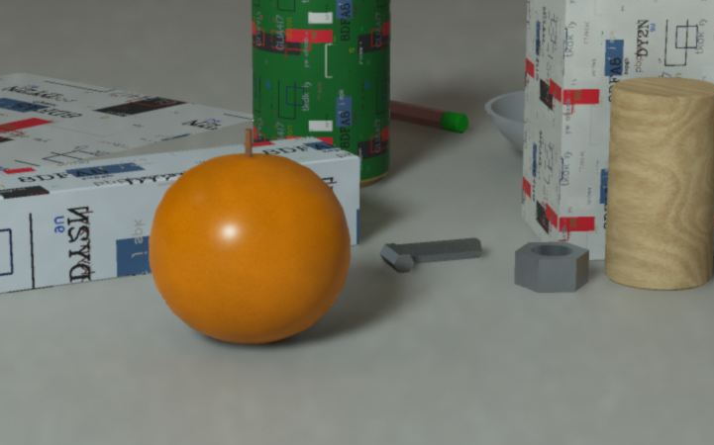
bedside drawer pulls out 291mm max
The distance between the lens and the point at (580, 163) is 824mm.
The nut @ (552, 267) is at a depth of 790mm.
